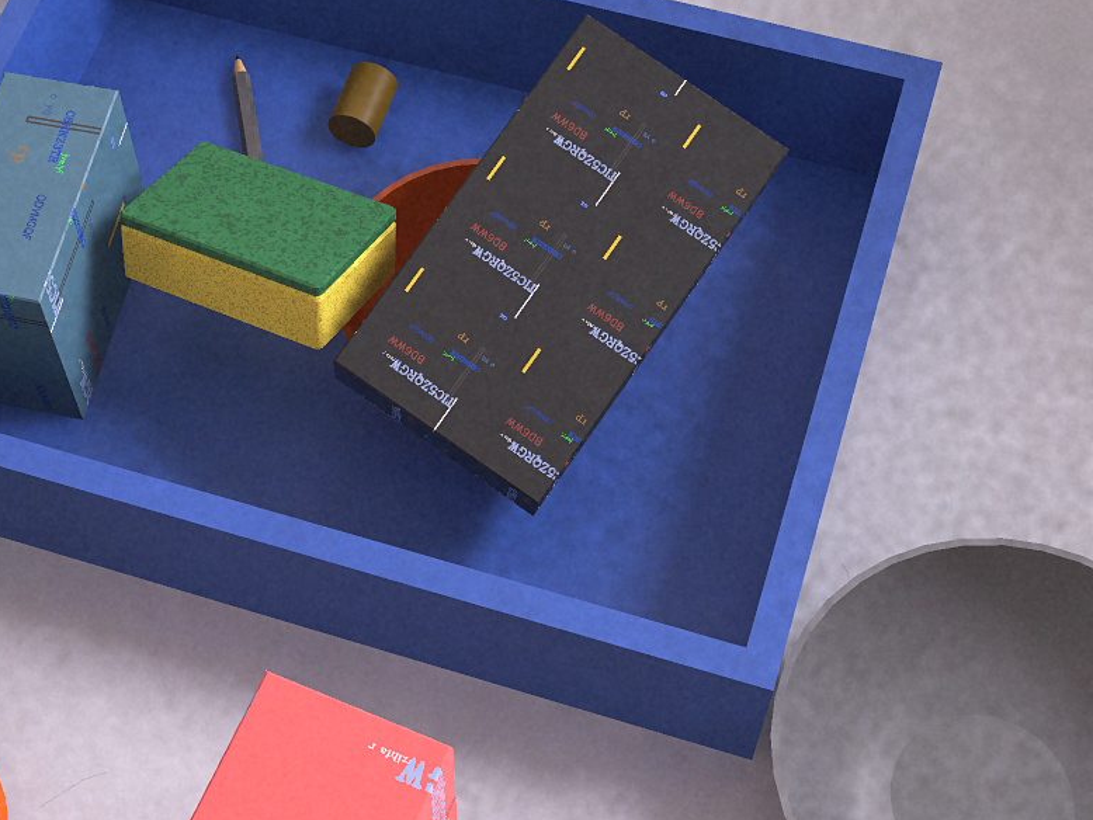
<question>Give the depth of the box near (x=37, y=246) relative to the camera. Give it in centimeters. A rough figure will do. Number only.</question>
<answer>83</answer>
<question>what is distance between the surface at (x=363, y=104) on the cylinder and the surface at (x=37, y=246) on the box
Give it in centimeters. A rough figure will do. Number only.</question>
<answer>19</answer>
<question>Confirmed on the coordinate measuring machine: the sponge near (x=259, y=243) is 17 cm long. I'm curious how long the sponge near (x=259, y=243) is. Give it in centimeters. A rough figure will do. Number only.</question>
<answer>17</answer>
